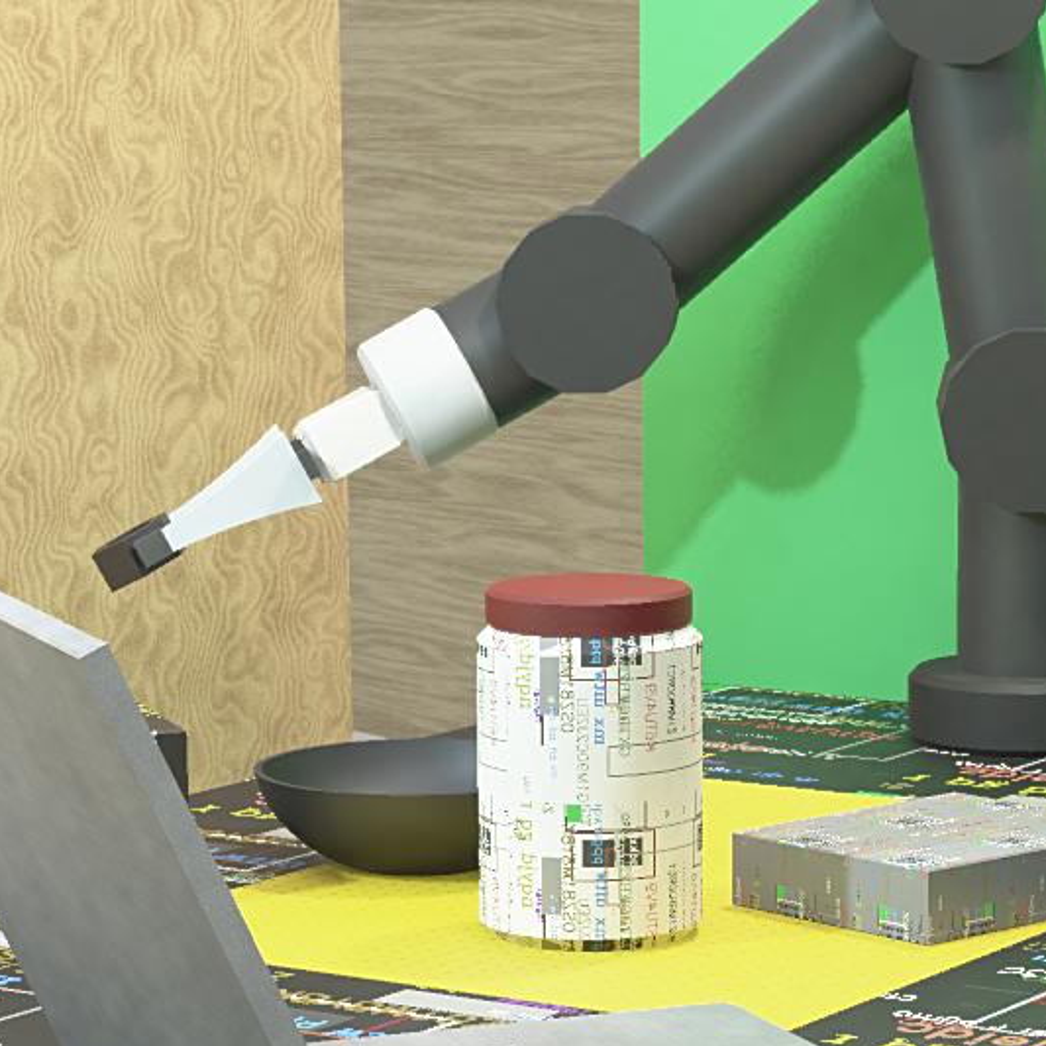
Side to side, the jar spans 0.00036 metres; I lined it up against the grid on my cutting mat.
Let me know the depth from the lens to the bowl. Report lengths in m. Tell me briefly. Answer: Maybe 1.78 metres.
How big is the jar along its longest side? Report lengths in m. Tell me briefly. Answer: About 0.14 metres.
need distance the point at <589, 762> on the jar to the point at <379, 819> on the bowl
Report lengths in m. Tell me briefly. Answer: Around 0.15 metres, point to point.
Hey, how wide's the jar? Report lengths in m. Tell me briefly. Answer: That 0.00036 metres doesn't fit this picture. I'd estimate 0.08 metres.
